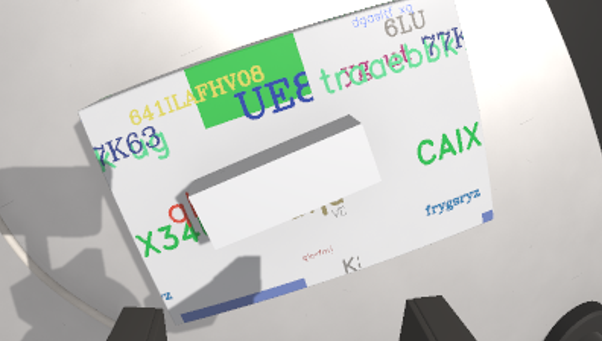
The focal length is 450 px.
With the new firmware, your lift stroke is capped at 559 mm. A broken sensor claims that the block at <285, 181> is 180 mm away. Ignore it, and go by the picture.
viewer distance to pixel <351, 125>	208 mm
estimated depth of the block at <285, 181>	208 mm
